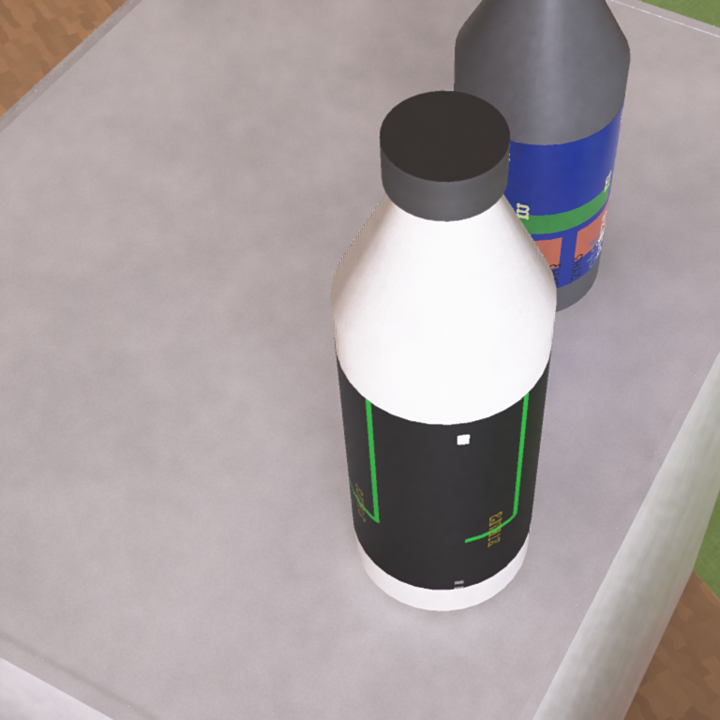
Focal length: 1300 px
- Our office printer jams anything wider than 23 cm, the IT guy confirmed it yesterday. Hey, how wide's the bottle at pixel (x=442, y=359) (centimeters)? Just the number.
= 5.7
